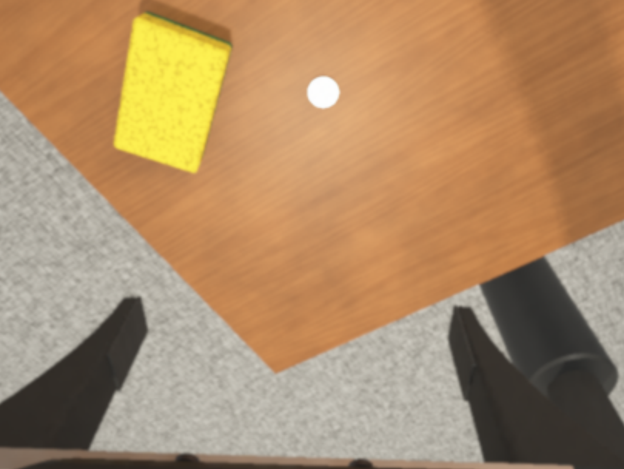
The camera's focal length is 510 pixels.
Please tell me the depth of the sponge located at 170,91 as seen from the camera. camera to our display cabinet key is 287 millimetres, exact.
approx. 333 millimetres
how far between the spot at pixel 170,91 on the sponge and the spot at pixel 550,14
approx. 253 millimetres
